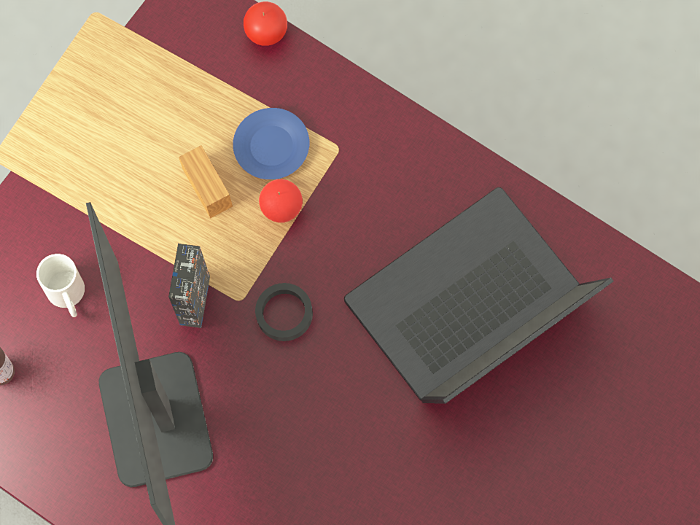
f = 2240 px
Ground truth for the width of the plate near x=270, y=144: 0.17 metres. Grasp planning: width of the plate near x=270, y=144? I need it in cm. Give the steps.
Real size ≈ 17.0 cm (from the question)
Answer: 17.0 cm
